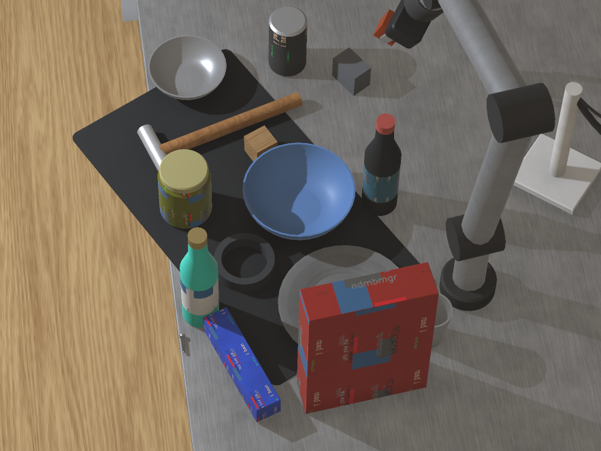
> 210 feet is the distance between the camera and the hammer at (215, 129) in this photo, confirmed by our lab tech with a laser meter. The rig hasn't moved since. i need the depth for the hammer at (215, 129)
I think there's been a mix-up: it looks like 12 feet, not 210 feet.
